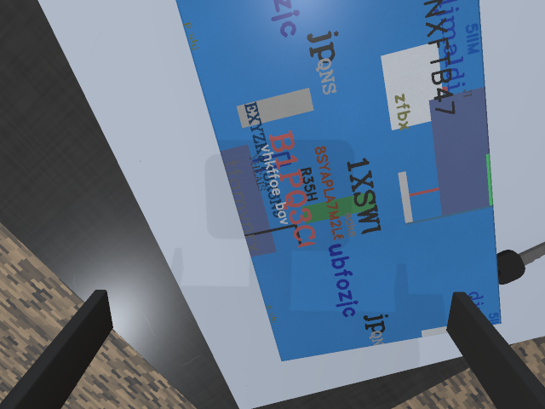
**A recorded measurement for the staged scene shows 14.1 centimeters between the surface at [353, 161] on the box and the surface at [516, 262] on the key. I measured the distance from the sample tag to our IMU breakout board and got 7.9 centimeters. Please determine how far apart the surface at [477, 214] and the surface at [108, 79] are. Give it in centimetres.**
18.6

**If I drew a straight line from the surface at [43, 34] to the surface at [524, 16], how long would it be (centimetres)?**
23.7

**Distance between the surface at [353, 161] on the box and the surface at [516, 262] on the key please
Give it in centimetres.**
14.1

